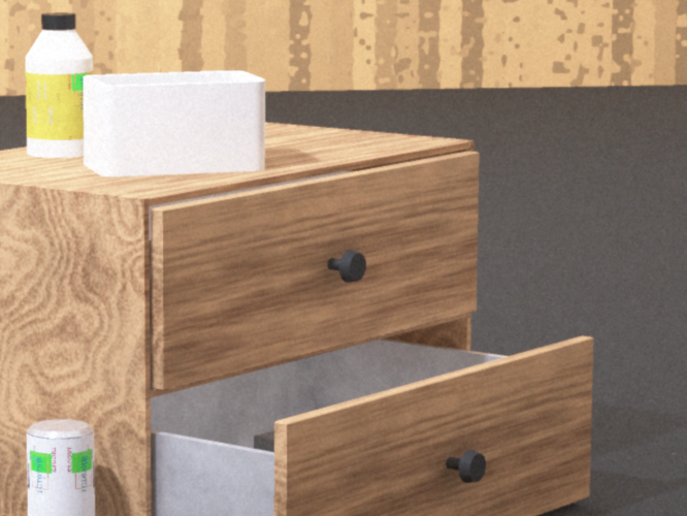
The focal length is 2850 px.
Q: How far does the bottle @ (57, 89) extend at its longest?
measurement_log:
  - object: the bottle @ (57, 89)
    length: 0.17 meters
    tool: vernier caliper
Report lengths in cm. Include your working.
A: True span ≈ 17.0 cm (given)
So the length is 17.0 cm.
